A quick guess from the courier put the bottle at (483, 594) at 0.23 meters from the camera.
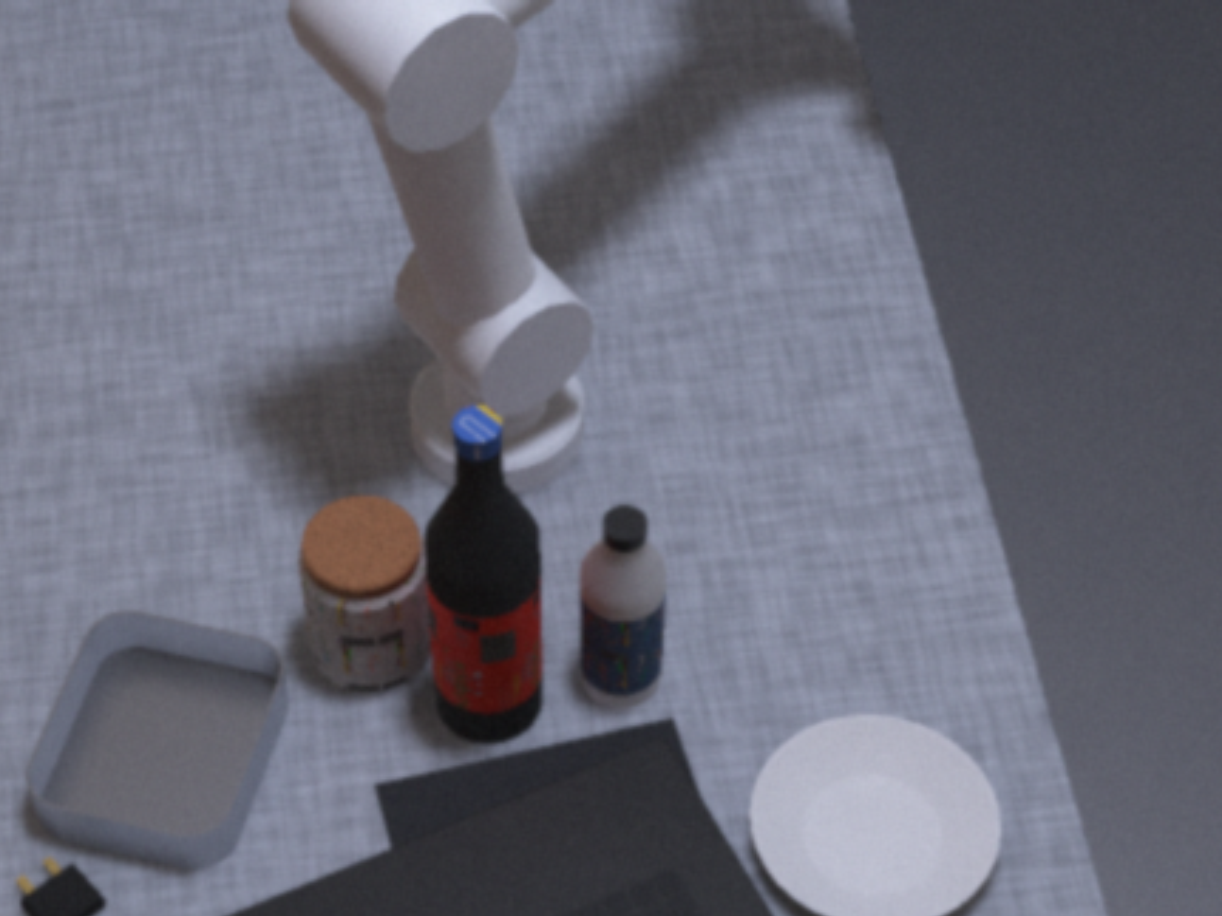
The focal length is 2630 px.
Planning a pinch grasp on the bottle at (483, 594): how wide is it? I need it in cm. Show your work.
Depth ≈ 169.4 cm
Opposite edges: (427, 575), (540, 573)
Apparent size = √((540 − 427)² + (575 − 573)²) = 113 px
Actual size = depth × apparent size / focal length = 169.4 × 113 / 2630 = 7.3 cm
